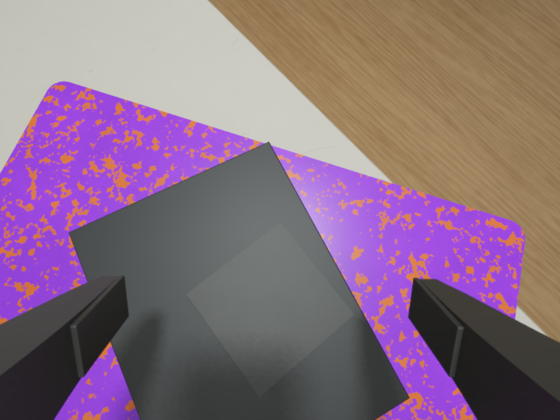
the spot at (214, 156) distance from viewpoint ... 26.6 centimetres
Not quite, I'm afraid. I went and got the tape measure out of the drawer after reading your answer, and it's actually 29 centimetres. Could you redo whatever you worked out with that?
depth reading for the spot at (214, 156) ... 29 centimetres
